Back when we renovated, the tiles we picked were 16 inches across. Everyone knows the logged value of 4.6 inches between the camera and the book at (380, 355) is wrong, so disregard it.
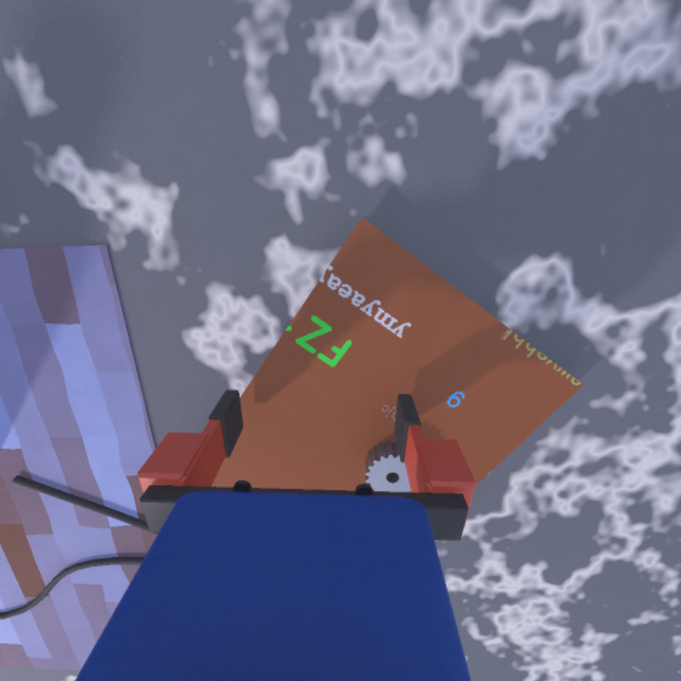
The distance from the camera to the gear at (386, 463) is 5.7 inches.
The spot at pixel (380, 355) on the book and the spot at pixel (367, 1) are 5.1 inches apart.
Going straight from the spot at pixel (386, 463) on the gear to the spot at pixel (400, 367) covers 1.8 inches.
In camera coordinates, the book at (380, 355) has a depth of 5.6 inches.
